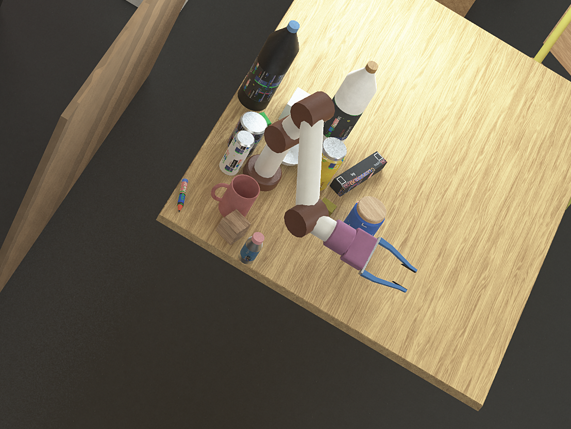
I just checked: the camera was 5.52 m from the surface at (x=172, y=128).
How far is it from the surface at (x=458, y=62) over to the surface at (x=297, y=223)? 0.92 m
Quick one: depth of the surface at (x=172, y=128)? 5.52 m
